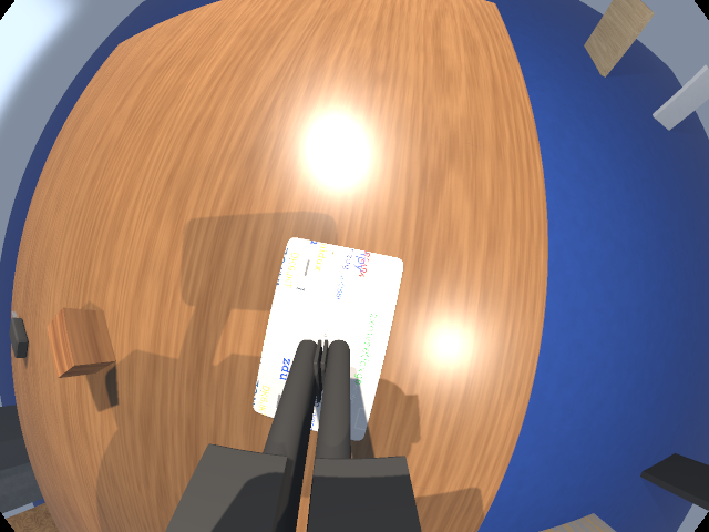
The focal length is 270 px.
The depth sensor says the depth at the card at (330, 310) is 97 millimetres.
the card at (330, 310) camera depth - 97 millimetres
